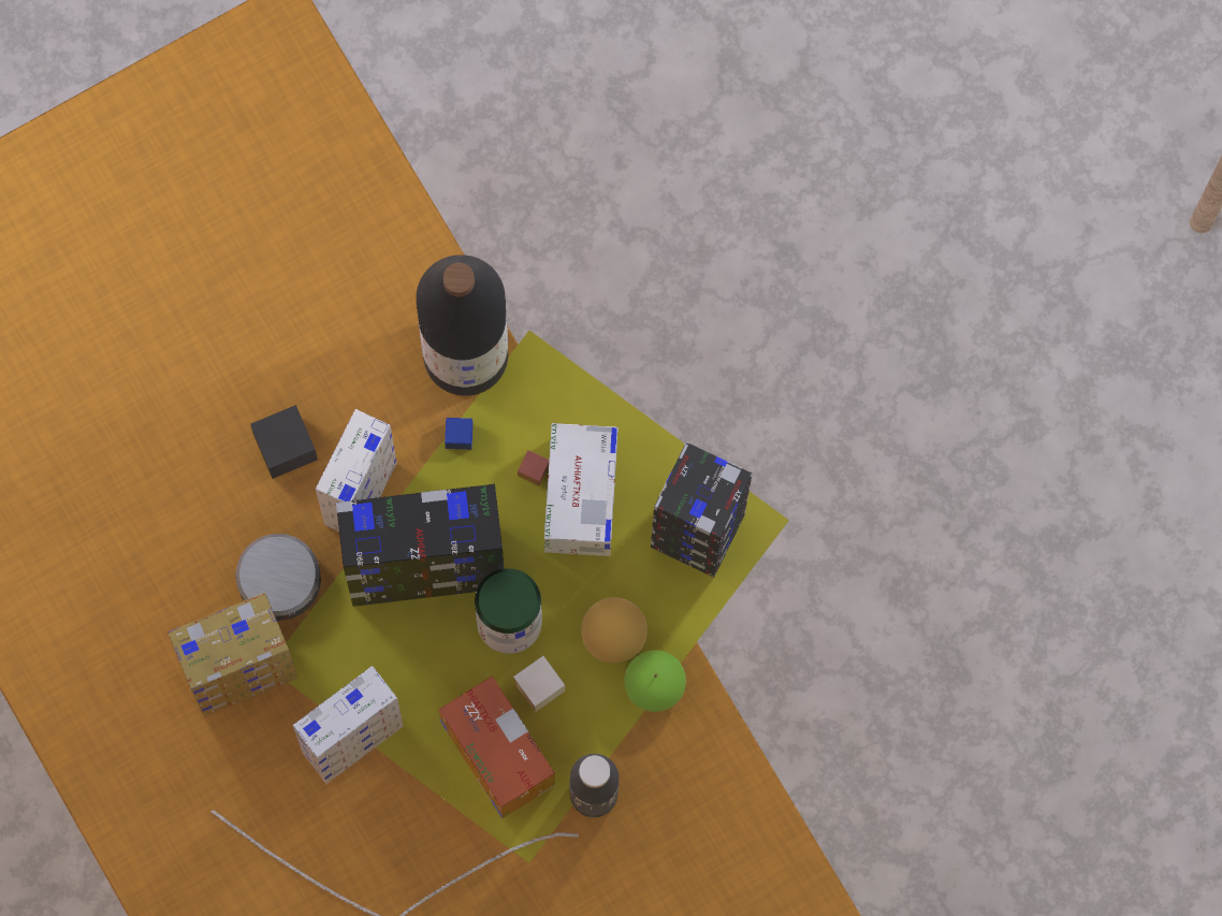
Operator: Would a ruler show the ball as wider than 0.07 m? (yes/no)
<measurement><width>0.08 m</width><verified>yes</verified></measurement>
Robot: yes
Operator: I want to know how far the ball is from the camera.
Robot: about 5.7 m
